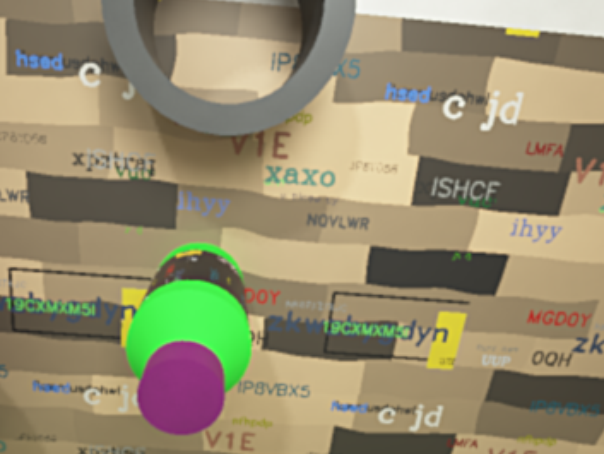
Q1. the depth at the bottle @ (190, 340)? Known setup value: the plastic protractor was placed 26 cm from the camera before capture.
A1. 13.8 cm

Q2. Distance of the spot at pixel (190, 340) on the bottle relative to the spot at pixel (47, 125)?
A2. 14.8 cm

